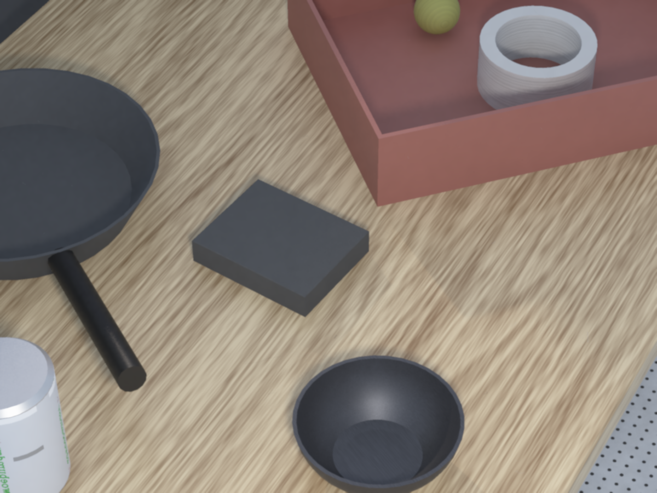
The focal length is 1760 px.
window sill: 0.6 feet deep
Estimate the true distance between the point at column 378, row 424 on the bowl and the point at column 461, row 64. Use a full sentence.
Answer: Measured in 3D, the distance from the point at column 378, row 424 on the bowl to the point at column 461, row 64 is 1.4 feet.
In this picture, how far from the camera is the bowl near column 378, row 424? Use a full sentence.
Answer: In camera coordinates, the bowl near column 378, row 424 has a depth of 4.2 feet.
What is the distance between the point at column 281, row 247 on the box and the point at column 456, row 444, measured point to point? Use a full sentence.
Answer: A straight line from the point at column 281, row 247 on the box to the point at column 456, row 444 would be 0.8 feet long.
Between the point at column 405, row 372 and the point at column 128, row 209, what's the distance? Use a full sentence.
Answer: A string stretched from the point at column 405, row 372 to the point at column 128, row 209 would measure 0.9 feet.
